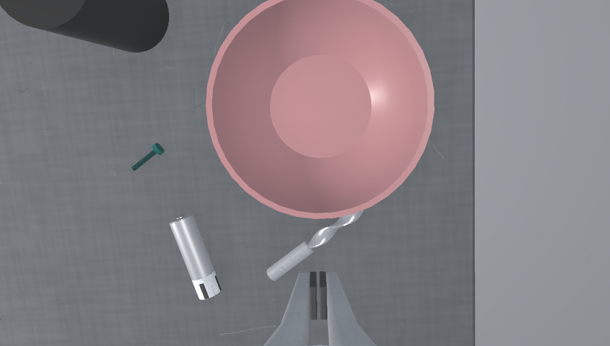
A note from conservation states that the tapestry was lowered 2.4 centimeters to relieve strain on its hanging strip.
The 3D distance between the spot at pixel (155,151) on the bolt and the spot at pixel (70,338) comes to 14.2 centimeters.
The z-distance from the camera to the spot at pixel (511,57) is 101.4 centimeters.
